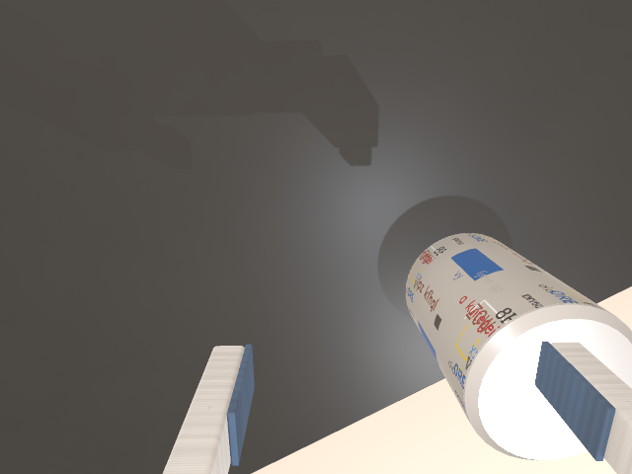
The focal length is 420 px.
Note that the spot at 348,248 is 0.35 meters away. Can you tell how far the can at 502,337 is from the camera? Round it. Roughly 0.22 meters.
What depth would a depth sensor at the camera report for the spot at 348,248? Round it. 0.35 meters.
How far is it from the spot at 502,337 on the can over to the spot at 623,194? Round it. Roughly 0.22 meters.
